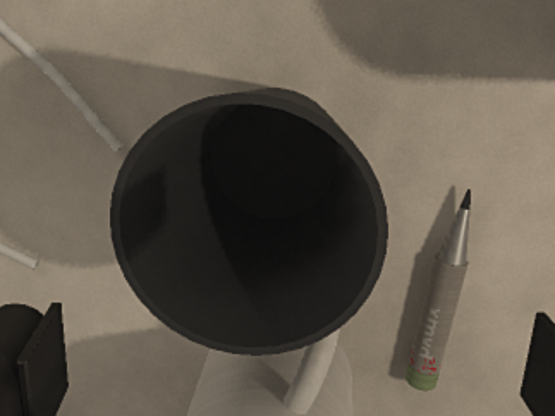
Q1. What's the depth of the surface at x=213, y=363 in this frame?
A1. 28.2 centimeters

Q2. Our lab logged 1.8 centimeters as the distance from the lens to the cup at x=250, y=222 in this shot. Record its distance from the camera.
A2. It looks closer to 27.9 centimeters, so I'd double-check that 1.8 centimeters.

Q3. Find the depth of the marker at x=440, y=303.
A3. 28.1 centimeters

